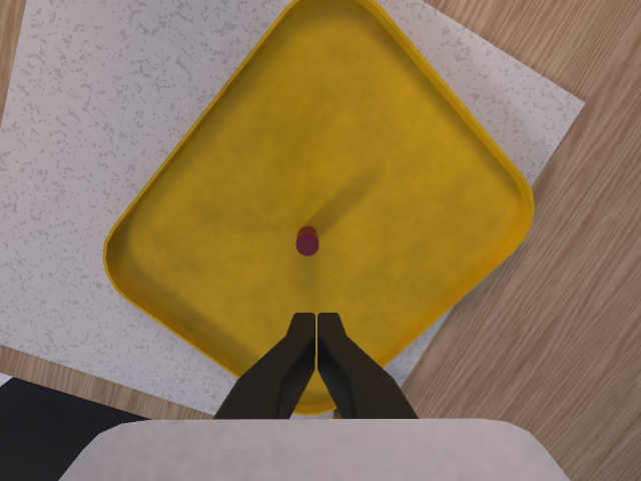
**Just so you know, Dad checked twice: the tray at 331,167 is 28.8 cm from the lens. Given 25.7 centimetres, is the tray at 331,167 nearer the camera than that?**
No

